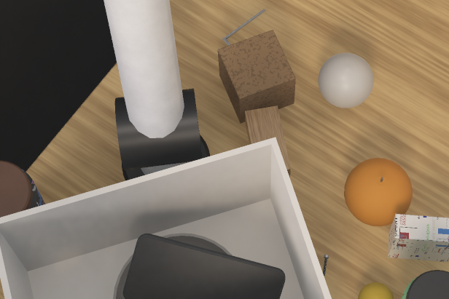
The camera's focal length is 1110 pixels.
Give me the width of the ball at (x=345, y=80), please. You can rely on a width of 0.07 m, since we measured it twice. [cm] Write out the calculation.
True size = 7.0 cm (your figure)
There's nothing to calculate: the width is 7.0 cm.
